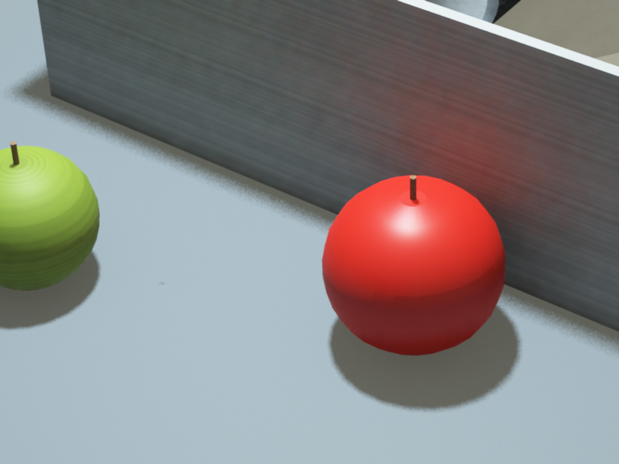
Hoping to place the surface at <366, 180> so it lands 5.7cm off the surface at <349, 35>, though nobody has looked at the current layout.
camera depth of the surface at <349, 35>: 78cm
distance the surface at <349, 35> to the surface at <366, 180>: 7.1cm
